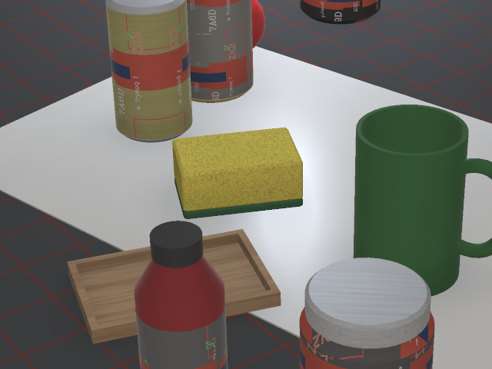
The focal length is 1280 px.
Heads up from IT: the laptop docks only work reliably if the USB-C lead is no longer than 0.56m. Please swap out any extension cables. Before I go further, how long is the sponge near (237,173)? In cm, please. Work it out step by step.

Depth ≈ 97.7 cm
Edges: (175, 179), (302, 166)
Span in the image = √((302 − 175)² + (179 − 166)²) = 128 px
True span = depth × span in the image / focal length = 97.7 × 128 / 1280 = 9.8 cm
